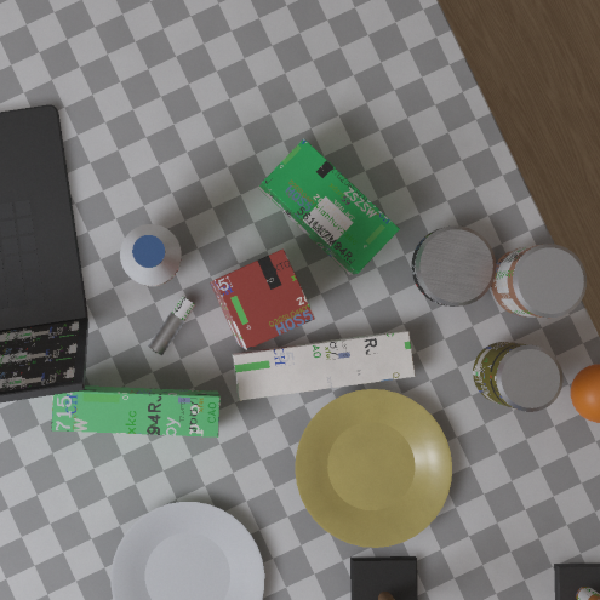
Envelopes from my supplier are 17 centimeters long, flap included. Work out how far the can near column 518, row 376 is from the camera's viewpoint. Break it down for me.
Physical size ≈ 6.2 cm
Endpoints: (513, 407), (521, 345)
Apparent size = √((521 − 513)² + (407 − 345)²) = 63 px
Focal length ≈ 1430 px
Distance from the camera = focal length × physical size / apparent size = 1430 × 6.2 / 63 = 140.7 cm
